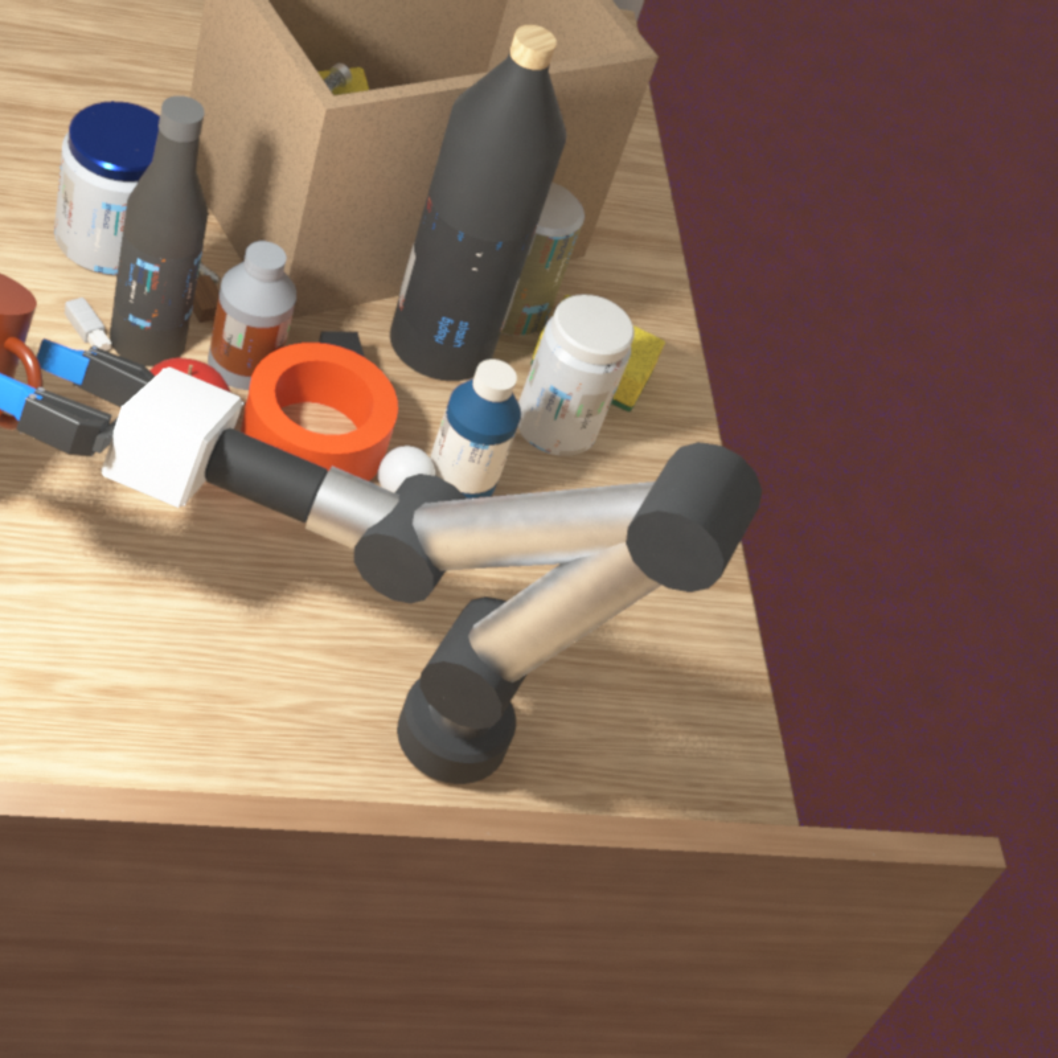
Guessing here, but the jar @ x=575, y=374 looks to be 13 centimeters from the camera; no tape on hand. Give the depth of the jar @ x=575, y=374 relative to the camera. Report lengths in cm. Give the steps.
True size ~ 6.6 cm
Edge pixels: (534, 359), (614, 391)
Size in the image = sqrt((614 - 534)**2 + (391 - 359)**2) = 86 px
Focal length ~ 2000 px
Depth = focal length * true size / size in the image = 2000 * 6.6 / 86 = 153.5 cm
